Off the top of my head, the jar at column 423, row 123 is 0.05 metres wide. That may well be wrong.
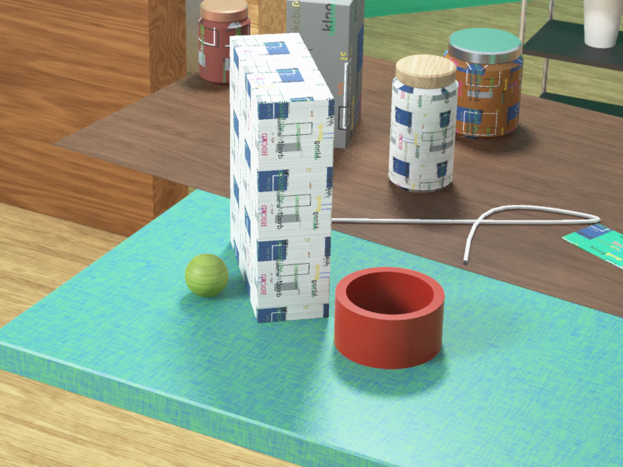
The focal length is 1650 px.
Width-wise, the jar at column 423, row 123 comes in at 0.07 metres.
